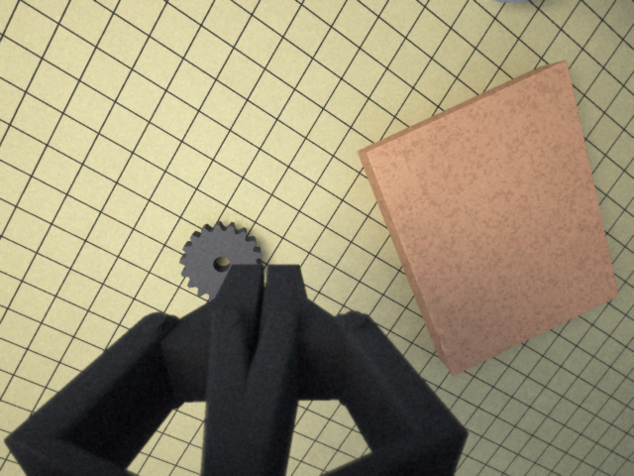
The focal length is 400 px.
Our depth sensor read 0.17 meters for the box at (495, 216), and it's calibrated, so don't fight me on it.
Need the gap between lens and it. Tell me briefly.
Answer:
According to the information above, 0.17 meters.
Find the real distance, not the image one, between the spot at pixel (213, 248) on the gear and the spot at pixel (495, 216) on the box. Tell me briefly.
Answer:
It comes to 0.12 meters.
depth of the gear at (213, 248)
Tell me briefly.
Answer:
The camera is 0.164 meters from the gear at (213, 248).
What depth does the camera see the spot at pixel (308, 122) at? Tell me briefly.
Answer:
It's 0.166 meters away.
